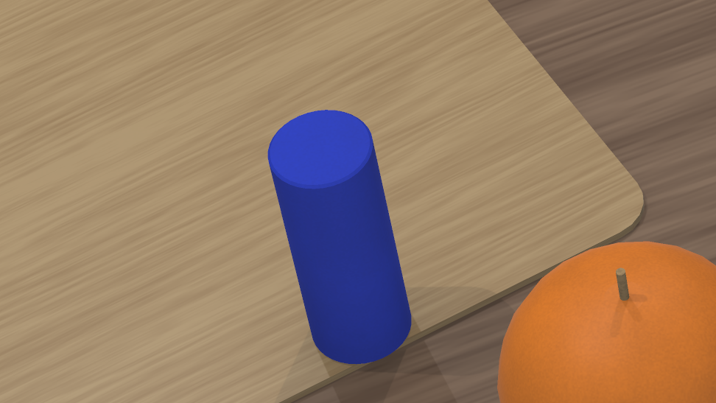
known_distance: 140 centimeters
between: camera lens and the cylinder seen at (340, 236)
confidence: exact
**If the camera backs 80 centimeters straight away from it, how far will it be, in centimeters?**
220

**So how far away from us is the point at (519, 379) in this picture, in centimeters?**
135.2

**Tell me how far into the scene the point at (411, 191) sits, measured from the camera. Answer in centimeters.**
150.5

